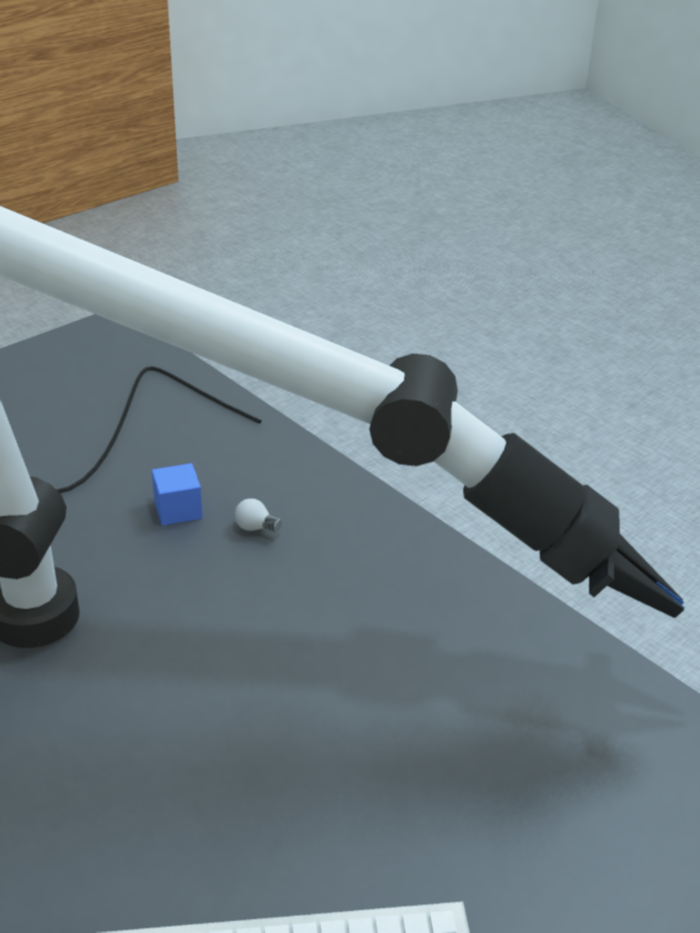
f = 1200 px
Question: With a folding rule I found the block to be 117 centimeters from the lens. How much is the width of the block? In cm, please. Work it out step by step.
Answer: Distance from the camera = 117.0 cm (your figure)
Edge pixels: (154, 497), (199, 490)
Apparent size = √((199 - 154)² + (497 - 490)²) = 46 px
Actual size = distance from the camera × apparent size / focal length = 117.0 × 46 / 1200 = 4.5 cm
